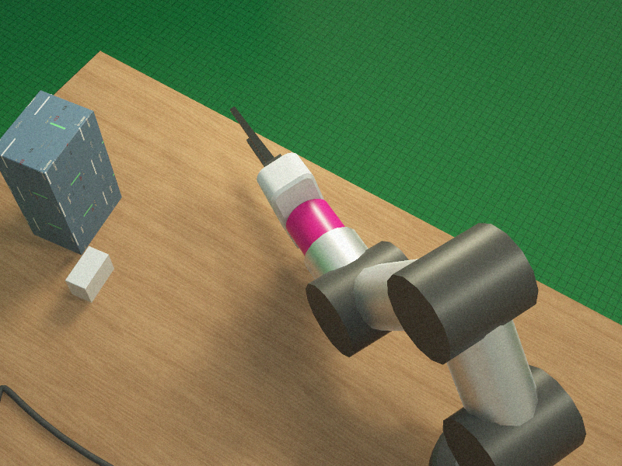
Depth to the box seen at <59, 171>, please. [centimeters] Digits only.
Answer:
84.2
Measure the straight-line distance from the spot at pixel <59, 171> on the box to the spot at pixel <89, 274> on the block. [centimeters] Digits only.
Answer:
12.8
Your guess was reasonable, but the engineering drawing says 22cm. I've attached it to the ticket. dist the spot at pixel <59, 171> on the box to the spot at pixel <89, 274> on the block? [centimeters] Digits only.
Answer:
22
